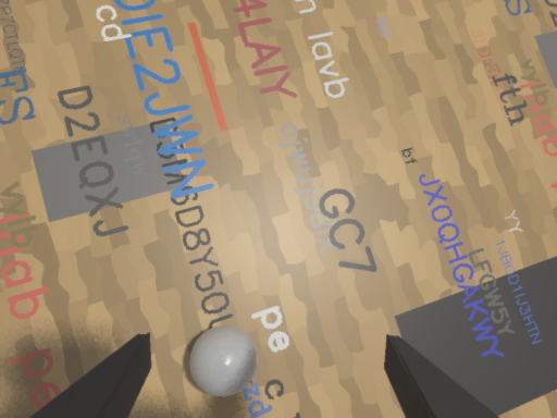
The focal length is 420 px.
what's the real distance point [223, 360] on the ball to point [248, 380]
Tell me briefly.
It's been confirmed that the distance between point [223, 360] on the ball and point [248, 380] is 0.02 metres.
A string stretched from point [223, 360] on the ball to point [248, 380] would measure 0.02 metres.
